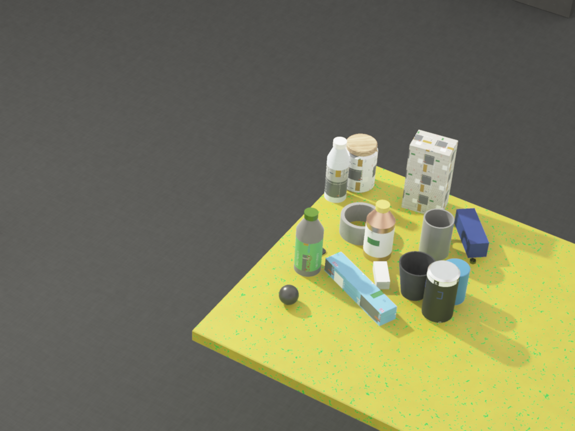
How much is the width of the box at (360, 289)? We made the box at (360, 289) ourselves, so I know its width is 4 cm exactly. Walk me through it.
True size = 4.0 cm, as given
Answer: 4.0 cm
